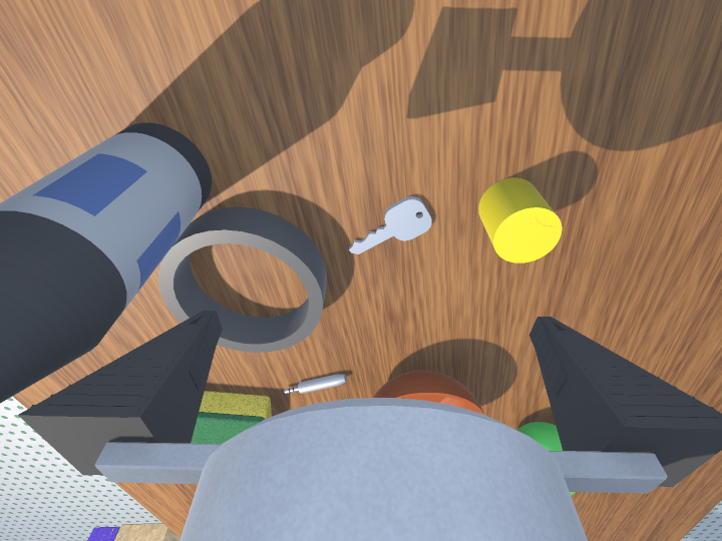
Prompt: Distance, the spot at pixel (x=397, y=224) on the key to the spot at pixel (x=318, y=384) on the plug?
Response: Around 5.9 in

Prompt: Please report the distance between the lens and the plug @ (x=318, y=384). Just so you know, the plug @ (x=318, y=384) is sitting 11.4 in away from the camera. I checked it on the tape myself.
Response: 11.4 in

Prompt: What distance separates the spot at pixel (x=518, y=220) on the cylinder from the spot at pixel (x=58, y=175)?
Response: Around 7.1 in

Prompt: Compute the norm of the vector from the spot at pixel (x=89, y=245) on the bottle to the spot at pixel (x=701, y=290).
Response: Around 12.5 in

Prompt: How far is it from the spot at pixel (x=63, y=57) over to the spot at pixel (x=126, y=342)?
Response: Around 7.4 in

